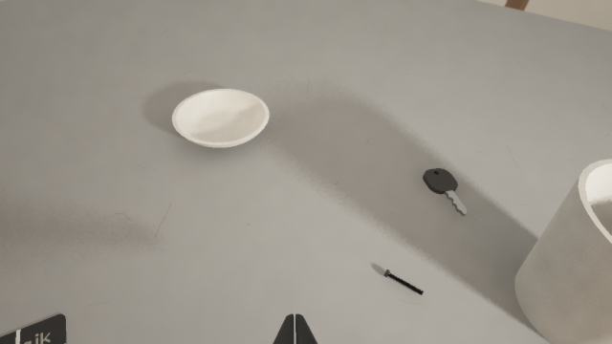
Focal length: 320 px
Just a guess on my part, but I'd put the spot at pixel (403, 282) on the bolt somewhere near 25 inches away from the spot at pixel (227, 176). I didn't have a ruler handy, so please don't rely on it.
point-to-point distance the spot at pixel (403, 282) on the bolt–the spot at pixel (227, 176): 5.7 inches.
